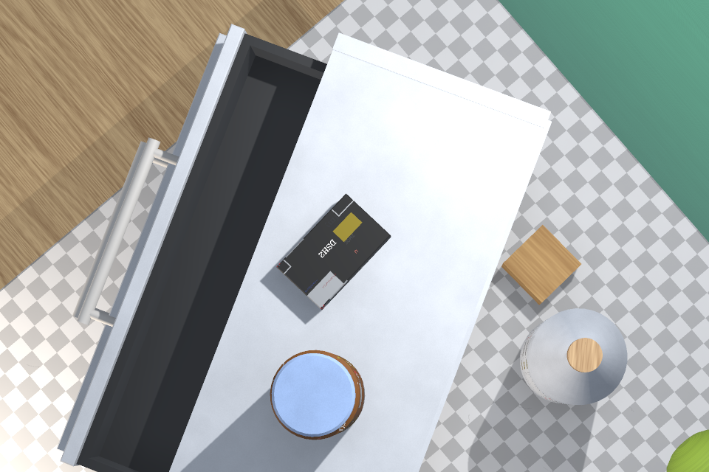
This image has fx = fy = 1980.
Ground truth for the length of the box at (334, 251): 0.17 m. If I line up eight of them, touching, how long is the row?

1.36 m.

